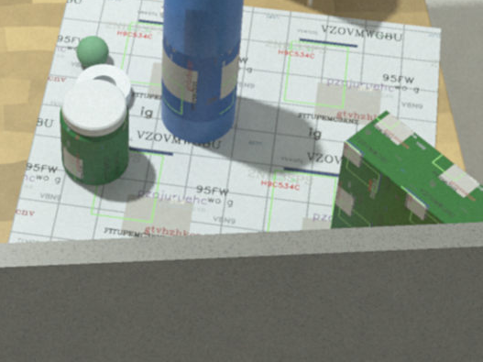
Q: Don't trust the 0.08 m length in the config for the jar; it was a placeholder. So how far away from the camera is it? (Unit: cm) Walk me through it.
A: Real size ≈ 12.2 cm
Edges: (94, 80), (94, 184)
Size in pixels = 184 − 80 = 104 px
Focal length ≈ 1680 px
Depth = focal length × real size / size in pixels = 1680 × 12.2 / 104 = 197.1 cm
